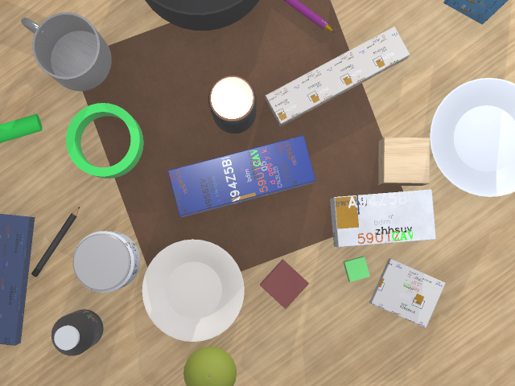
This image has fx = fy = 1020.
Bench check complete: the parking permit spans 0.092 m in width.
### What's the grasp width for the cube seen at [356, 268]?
0.03 m.

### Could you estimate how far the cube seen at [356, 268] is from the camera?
1.39 m.

